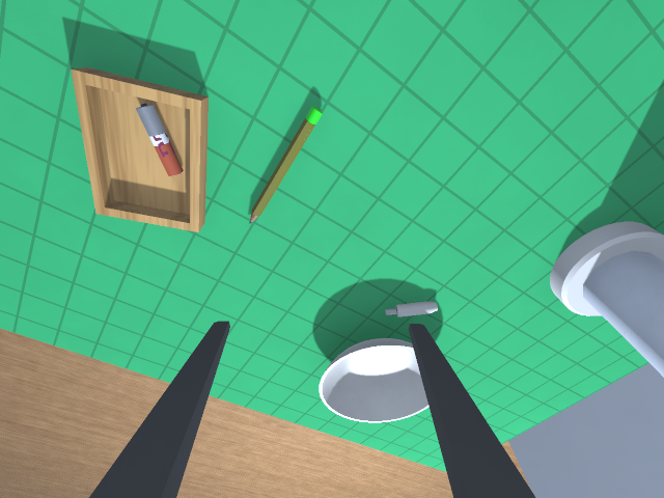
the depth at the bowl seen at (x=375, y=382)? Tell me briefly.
Approximately 36.4 cm.
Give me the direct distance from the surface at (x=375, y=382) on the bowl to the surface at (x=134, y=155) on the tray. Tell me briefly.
About 31.9 cm, straight-line.
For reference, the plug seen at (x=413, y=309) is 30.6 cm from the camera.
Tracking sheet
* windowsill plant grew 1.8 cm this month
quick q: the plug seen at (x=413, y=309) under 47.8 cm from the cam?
yep
